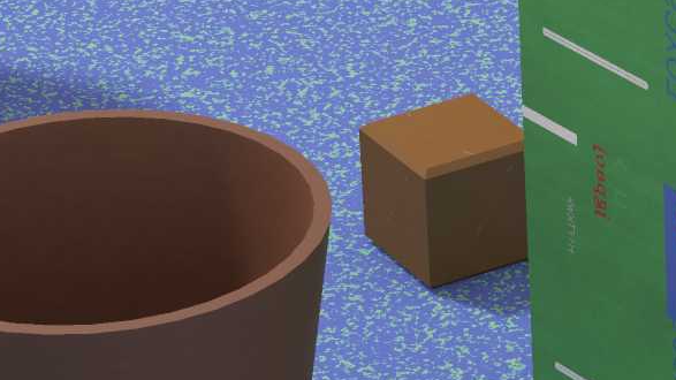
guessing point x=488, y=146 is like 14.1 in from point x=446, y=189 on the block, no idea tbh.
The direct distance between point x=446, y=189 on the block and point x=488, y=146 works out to 0.5 in.
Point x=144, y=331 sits 33.9 in from the camera.
